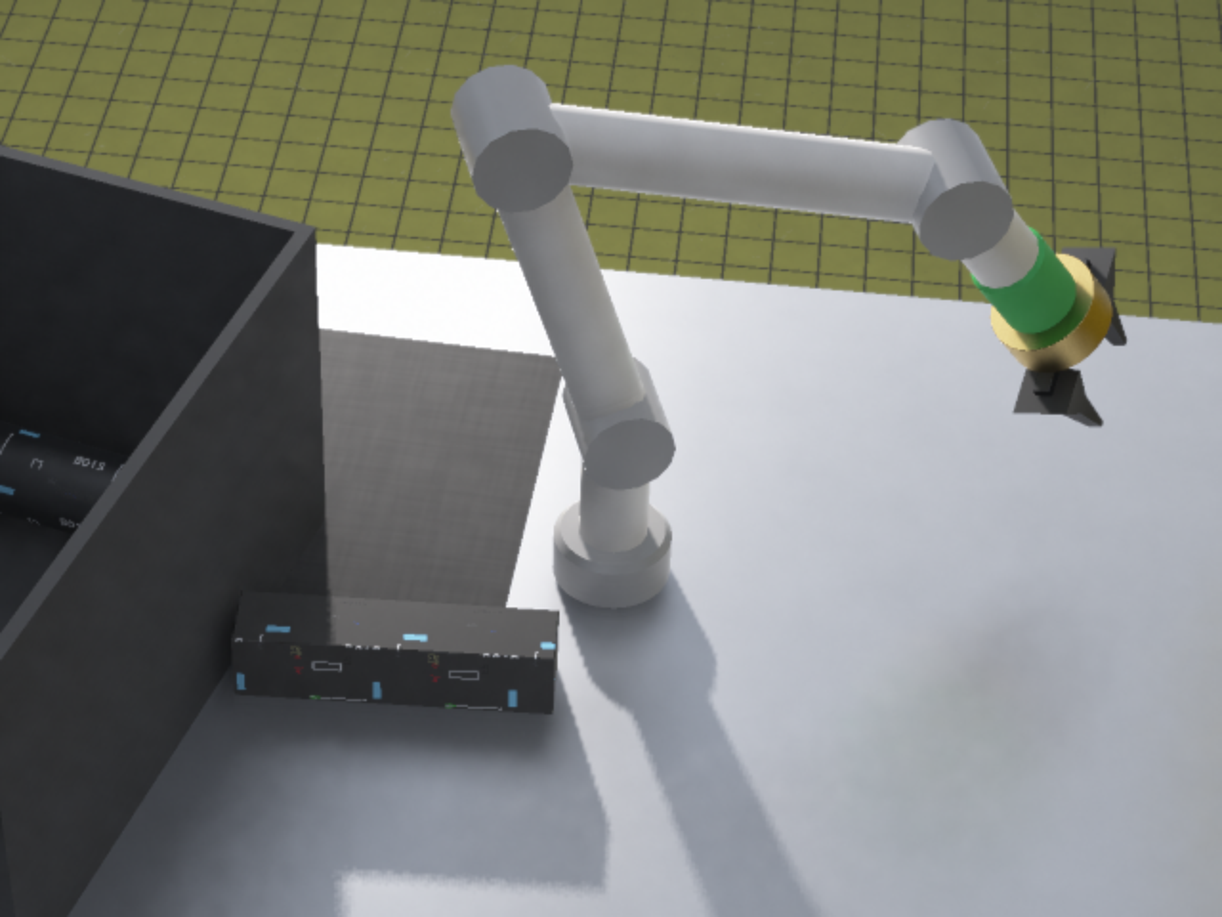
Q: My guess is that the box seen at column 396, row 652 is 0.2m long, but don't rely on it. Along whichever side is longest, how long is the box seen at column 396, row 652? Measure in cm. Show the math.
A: Depth ≈ 173.3 cm
Edges: (231, 642), (557, 662)
Span in pixels = sqrt((557 - 231)^2 + (662 - 642)^2) = 327 px
Focal length ≈ 3120 px
Physical span = depth * span in pixels / focal length = 173.3 * 327 / 3120 = 18.2 cm
